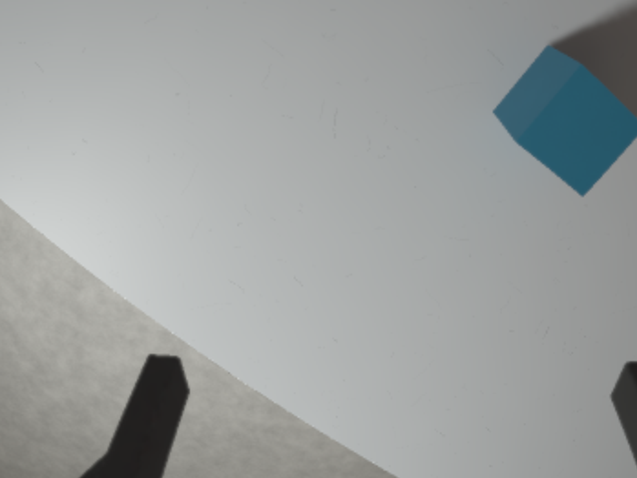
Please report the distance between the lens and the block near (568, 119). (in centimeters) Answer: 17.7cm.
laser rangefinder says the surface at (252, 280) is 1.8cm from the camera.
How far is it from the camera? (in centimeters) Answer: That 1.8cm doesn't fit this picture. I'd estimate 27.2cm.
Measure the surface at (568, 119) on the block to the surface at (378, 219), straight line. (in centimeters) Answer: 10.3cm.
